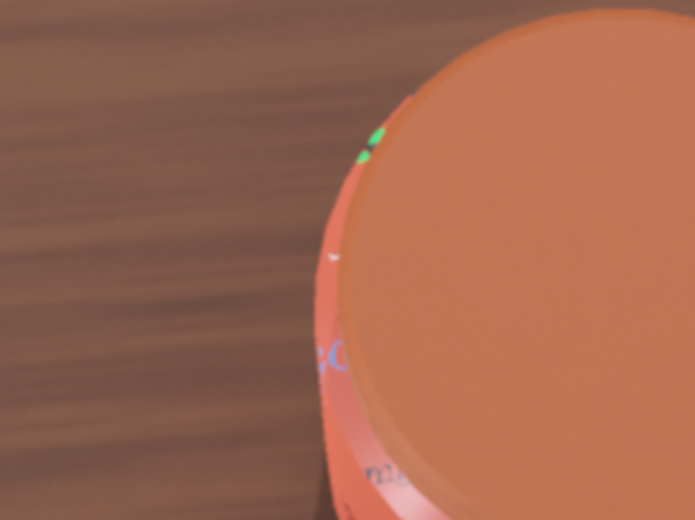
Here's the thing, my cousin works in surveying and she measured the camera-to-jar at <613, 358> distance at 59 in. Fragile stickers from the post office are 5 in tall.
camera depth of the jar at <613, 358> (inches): 59
